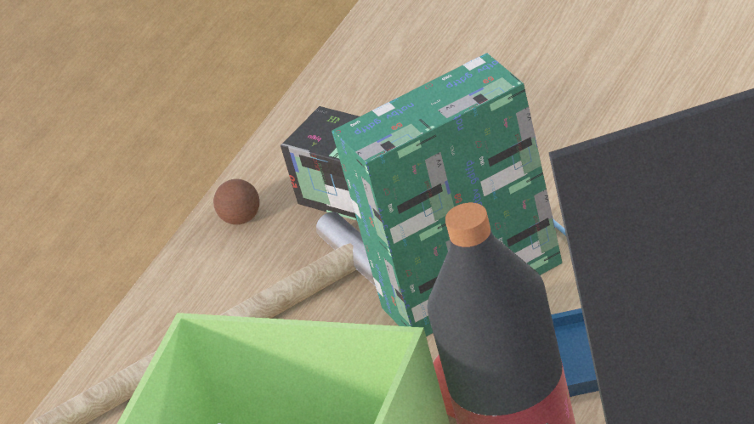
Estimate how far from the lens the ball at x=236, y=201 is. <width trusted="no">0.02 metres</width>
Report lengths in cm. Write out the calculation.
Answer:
Real size: about 4.1 cm
Edges: (213, 201), (258, 201)
Apparent size = 258 - 213 = 45 px
Focal length: about 2480 px
Depth = focal length * real size / apparent size = 2480 * 4.1 / 45 = 226.0 cm
